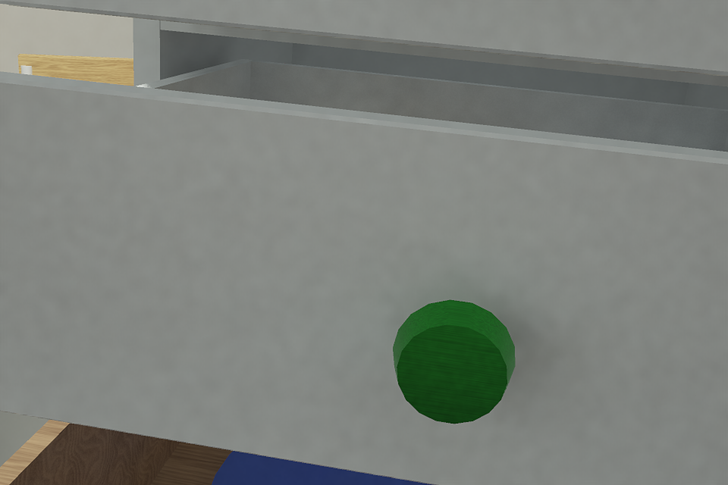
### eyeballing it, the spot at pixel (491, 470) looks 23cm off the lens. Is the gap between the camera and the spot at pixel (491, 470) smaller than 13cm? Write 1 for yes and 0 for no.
0

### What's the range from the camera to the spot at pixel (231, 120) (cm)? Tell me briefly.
About 18cm.

